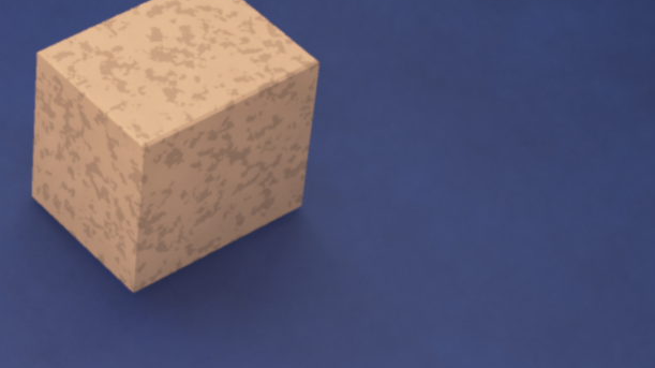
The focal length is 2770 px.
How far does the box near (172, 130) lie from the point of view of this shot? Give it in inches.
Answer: 29.1 in
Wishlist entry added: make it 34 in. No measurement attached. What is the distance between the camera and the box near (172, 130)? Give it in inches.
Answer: 29.1 in
